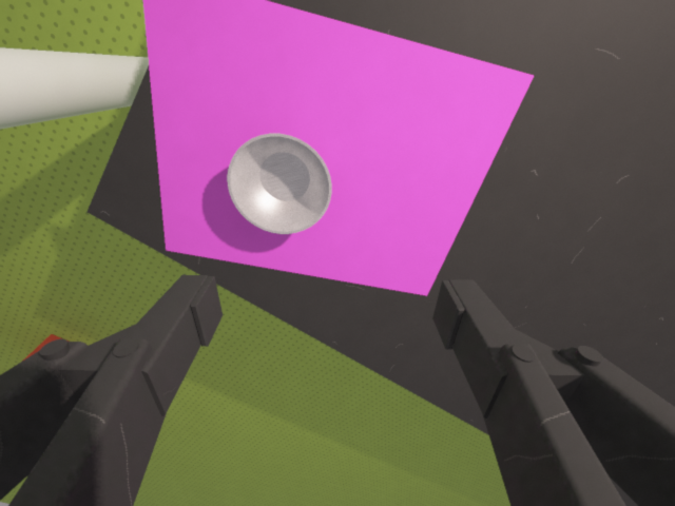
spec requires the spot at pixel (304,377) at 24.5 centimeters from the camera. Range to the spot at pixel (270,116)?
approx. 33.4 centimeters
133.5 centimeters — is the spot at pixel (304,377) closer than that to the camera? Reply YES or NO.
NO
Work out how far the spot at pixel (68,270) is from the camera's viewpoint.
approx. 141.5 centimeters
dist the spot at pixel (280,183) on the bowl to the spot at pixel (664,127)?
approx. 45.3 centimeters
